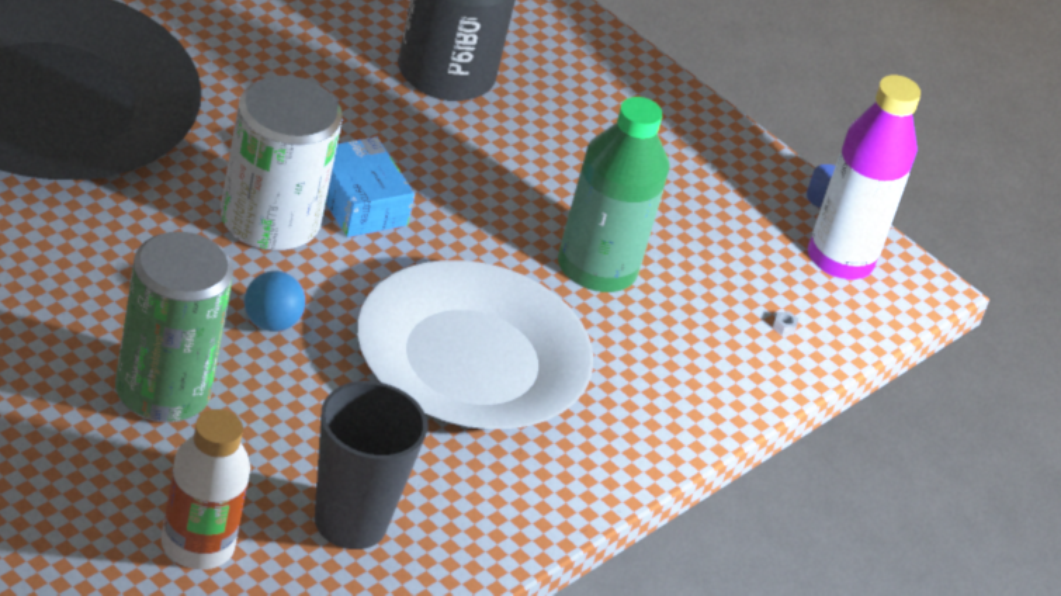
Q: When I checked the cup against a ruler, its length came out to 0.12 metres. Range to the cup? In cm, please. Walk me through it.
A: True size = 12.0 cm (from the question)
Opposite edges: (365, 547), (376, 381)
Apparent size = sqrt((376 - 365)**2 + (547 - 381)**2) = 166 px
Focal length ~ 3160 px
Depth = focal length * true size / apparent size = 3160 * 12.0 / 166 = 228.4 cm
